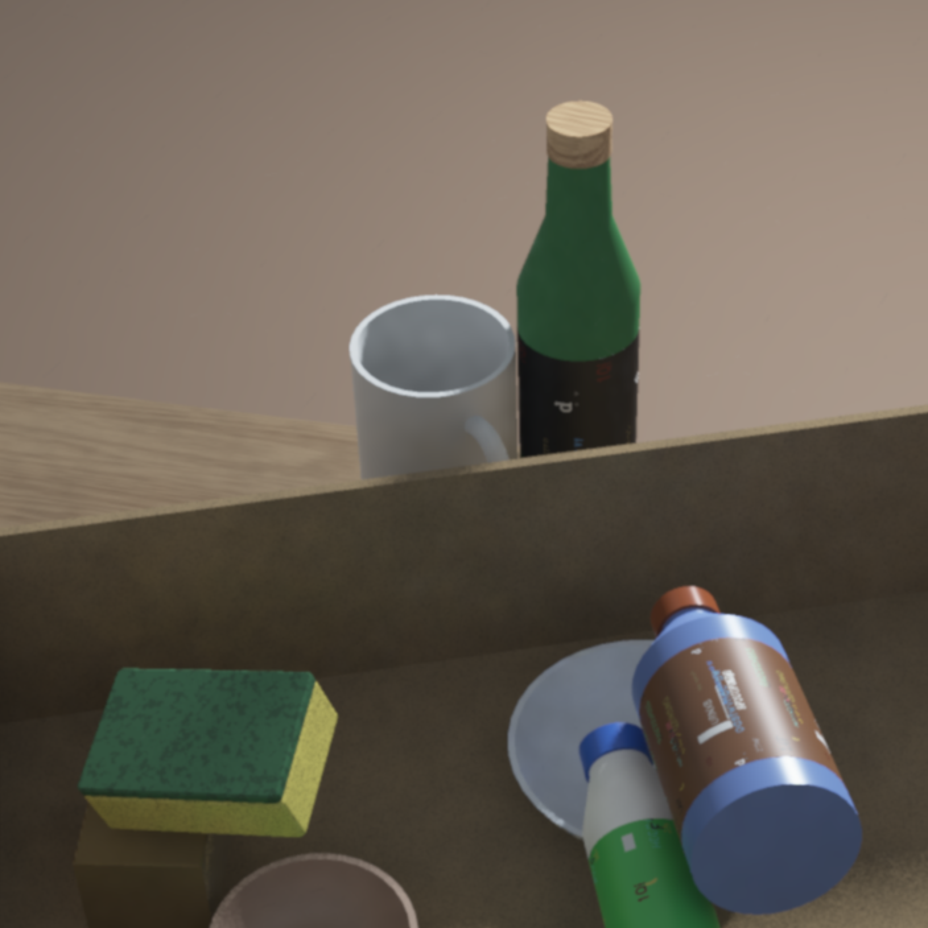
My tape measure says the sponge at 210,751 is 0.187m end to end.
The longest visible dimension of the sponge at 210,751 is 0.187m.
